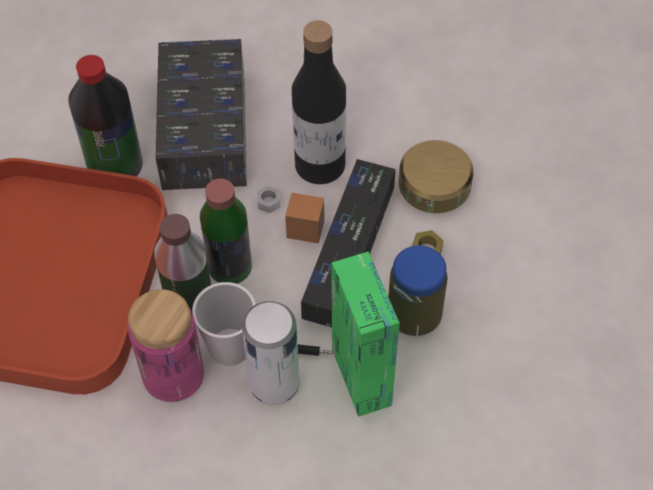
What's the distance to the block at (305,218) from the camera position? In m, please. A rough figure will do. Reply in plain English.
Approximately 1.4 meters.
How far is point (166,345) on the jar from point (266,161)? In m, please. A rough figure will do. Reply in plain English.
Close to 0.3 meters.
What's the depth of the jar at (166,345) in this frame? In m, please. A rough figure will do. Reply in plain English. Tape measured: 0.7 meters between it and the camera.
Using the given value, 0.7 meters.
